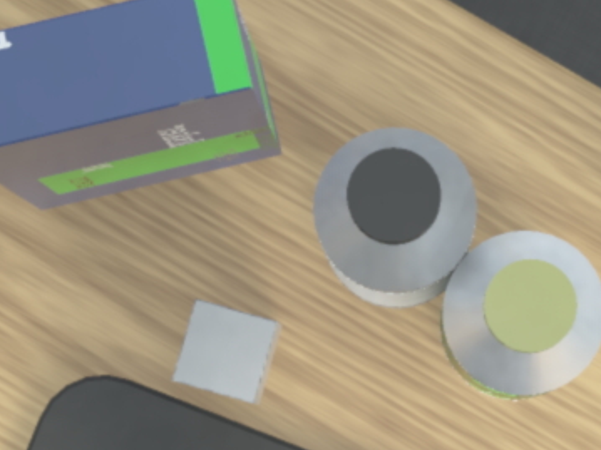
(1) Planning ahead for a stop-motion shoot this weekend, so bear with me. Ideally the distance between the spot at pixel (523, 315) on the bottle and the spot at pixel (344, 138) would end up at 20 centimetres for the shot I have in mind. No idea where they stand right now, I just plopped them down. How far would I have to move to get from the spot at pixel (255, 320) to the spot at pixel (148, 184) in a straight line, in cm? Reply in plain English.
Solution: My estimate is 7.3 centimetres.
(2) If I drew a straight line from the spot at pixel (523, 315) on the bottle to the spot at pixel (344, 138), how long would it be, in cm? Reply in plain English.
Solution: Just about 17.2 centimetres.
